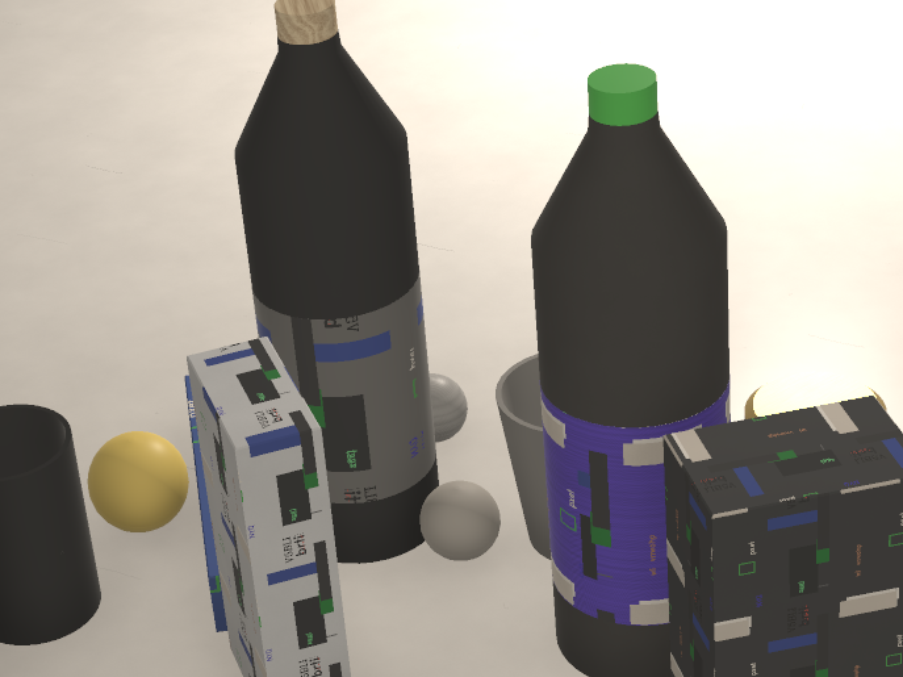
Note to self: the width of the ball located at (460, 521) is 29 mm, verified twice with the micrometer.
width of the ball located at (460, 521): 29 mm.
